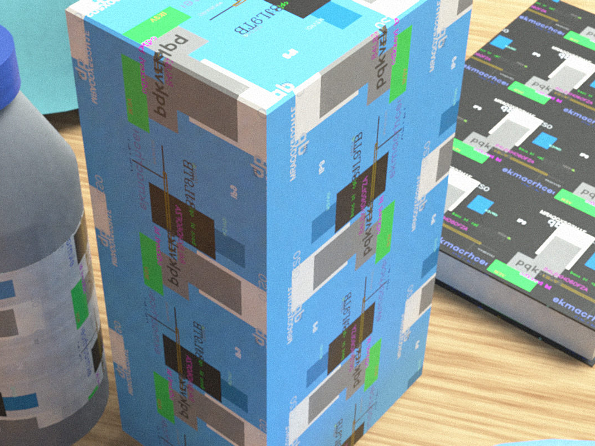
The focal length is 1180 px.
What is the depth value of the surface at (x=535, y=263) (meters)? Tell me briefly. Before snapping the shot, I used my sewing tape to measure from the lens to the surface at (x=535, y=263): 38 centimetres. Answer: Using the given value, 0.38 m.
